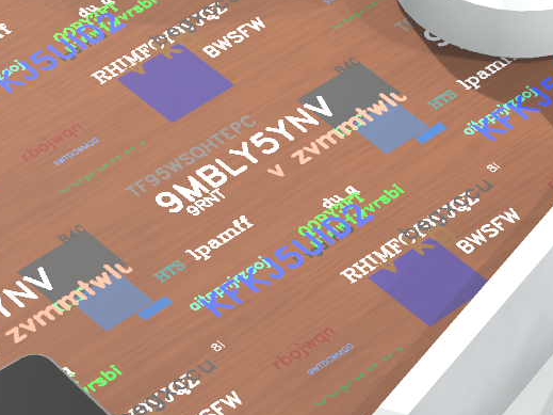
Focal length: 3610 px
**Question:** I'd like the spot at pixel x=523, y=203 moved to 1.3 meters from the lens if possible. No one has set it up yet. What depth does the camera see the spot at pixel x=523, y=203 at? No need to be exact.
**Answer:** It's about 1.5 meters away.

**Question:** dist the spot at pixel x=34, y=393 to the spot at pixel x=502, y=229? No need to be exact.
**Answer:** Roughly 0.2 meters in a straight line.

